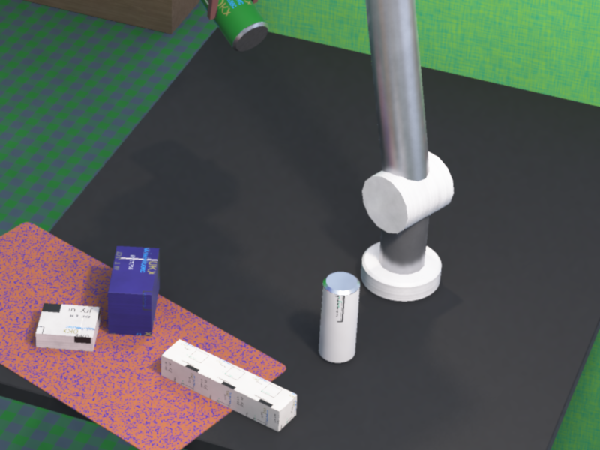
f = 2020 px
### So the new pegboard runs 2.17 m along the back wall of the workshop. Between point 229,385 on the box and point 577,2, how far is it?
around 1.04 m

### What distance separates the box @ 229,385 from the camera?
around 2.83 m

